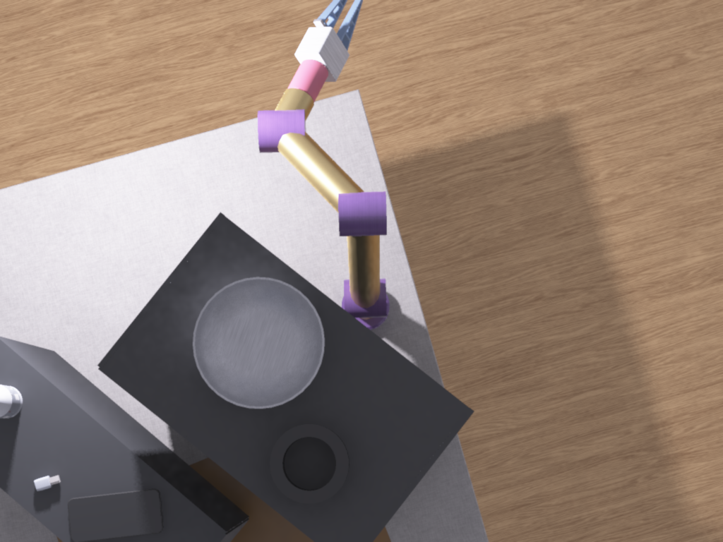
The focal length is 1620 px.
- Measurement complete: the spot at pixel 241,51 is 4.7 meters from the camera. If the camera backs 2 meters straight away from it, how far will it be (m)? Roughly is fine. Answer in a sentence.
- It works out to 6.7 meters.
